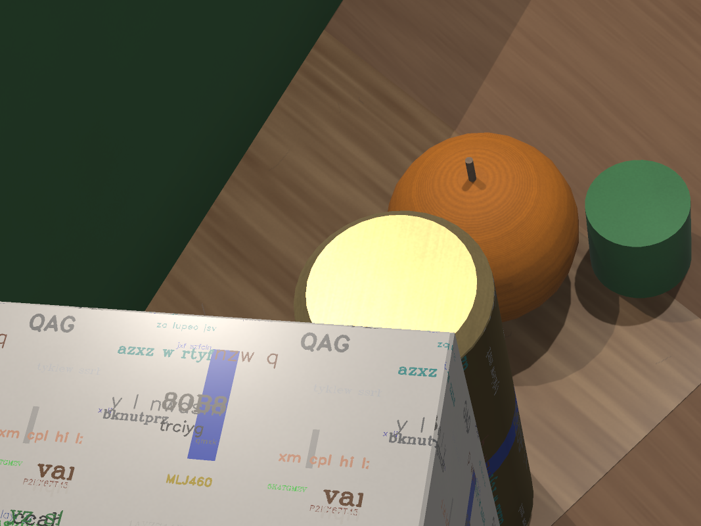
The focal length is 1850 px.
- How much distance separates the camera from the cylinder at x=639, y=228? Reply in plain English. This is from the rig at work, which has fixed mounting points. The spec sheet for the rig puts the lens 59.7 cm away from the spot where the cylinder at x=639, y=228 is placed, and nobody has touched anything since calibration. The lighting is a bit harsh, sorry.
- Depth: 59.7 cm.
